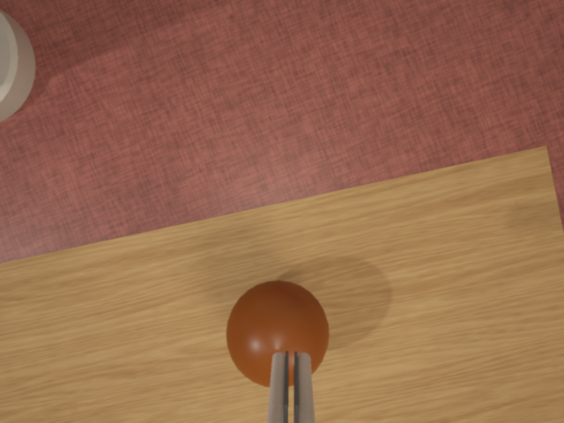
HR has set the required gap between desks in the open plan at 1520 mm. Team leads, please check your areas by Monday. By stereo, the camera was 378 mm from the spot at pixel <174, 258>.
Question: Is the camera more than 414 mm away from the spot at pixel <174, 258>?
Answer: No

